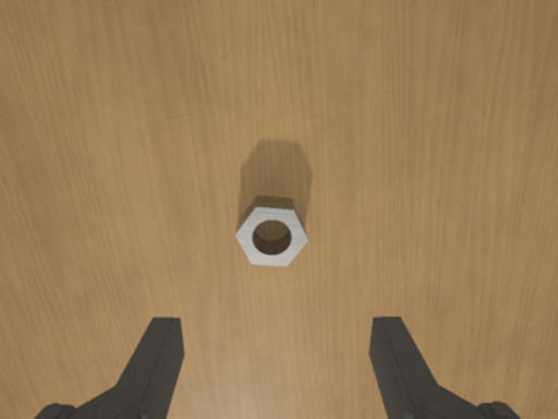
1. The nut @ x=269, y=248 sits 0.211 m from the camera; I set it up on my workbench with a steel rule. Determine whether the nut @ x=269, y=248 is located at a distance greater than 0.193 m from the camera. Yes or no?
yes
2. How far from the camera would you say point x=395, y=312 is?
0.24 m
